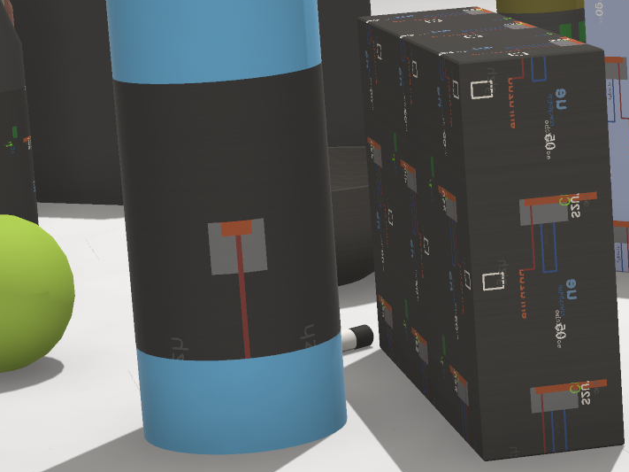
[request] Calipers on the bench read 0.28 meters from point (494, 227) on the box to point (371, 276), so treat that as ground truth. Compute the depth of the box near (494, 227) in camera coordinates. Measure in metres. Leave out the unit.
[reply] 0.687
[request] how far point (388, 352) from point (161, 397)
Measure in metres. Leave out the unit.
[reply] 0.119
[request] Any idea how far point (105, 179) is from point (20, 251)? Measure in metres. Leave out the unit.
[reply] 0.347
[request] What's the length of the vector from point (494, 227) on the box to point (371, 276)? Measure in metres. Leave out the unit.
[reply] 0.28
